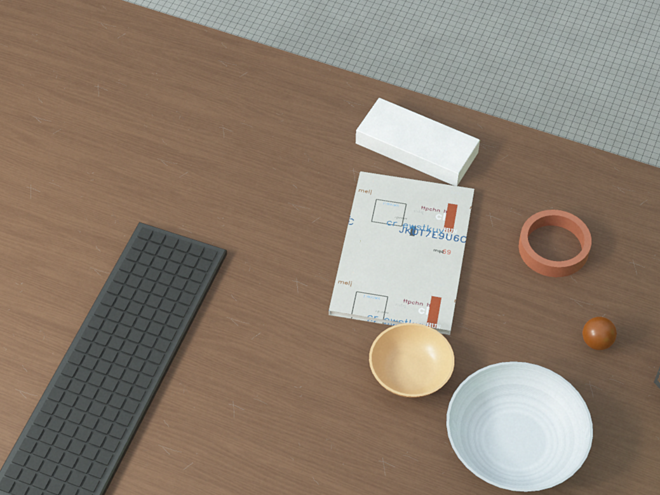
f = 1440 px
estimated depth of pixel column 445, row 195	2 m.
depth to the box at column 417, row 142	2.03 m.
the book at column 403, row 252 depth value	1.94 m.
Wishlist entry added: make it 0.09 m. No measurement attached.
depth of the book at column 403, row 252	1.94 m.
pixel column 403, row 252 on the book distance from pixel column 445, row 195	0.11 m.
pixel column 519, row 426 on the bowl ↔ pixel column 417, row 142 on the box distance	0.45 m.
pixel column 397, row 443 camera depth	1.79 m.
